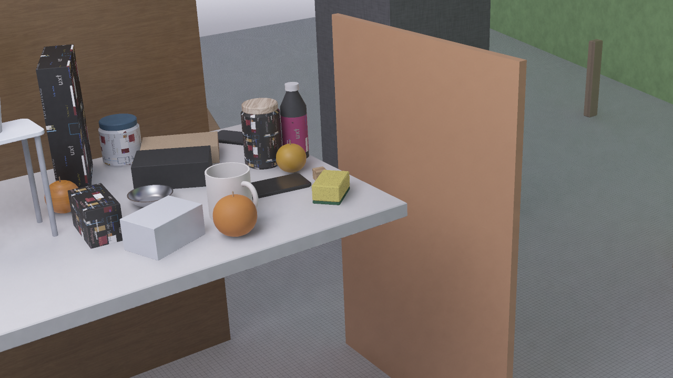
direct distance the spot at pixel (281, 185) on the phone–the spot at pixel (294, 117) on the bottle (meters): 0.18
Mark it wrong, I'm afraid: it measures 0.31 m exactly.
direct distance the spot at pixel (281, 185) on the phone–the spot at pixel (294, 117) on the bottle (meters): 0.31
